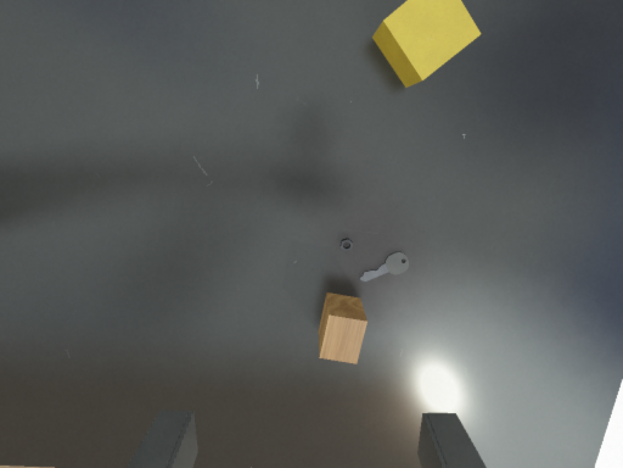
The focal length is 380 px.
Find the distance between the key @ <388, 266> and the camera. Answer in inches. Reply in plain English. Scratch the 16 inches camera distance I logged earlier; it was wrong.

The distance between the lens and the key @ <388, 266> is 13.1 inches.

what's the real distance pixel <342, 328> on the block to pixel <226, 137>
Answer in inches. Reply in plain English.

The distance from pixel <342, 328> on the block to pixel <226, 137> is 7.1 inches.

